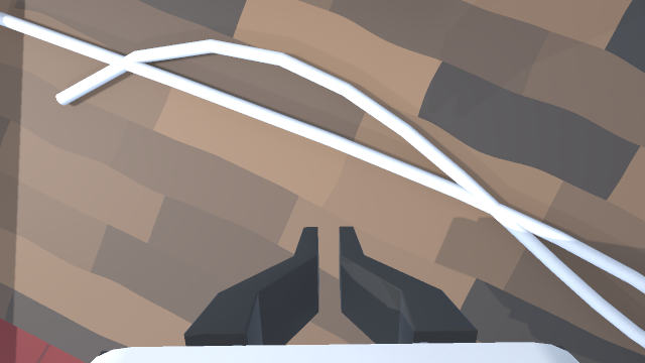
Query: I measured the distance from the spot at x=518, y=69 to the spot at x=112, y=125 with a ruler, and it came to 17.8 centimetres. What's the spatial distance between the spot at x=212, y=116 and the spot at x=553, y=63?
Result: 14.3 centimetres
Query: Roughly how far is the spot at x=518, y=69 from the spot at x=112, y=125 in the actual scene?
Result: 17.8 centimetres
